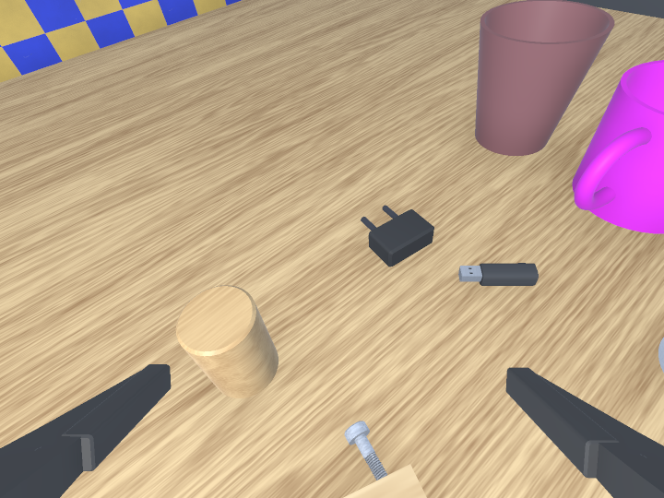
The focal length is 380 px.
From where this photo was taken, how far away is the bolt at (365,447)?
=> Around 17 cm.
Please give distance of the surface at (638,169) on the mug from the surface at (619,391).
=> Around 13 cm.
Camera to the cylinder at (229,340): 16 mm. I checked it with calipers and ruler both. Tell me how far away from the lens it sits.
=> That 16 mm doesn't fit this picture. I'd estimate 16 cm.
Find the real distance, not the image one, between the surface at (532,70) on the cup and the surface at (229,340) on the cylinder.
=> Around 25 cm.
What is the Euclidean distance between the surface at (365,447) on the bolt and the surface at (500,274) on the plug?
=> Around 12 cm.
